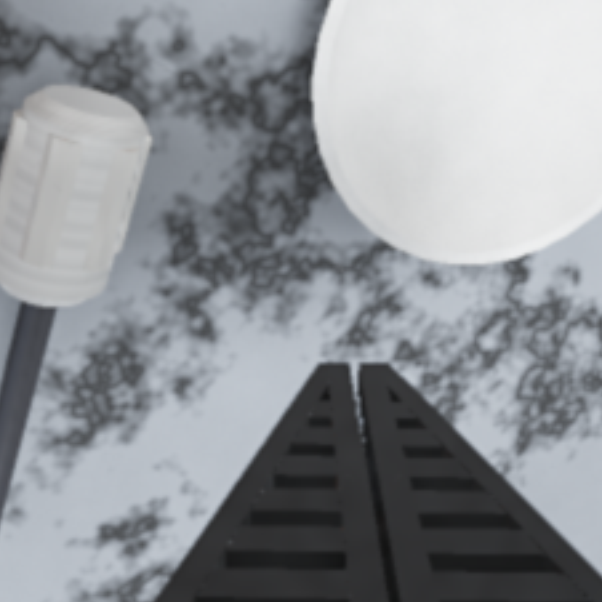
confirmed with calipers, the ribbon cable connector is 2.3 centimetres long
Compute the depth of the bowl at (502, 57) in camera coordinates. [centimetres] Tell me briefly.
Around 19.5 centimetres.

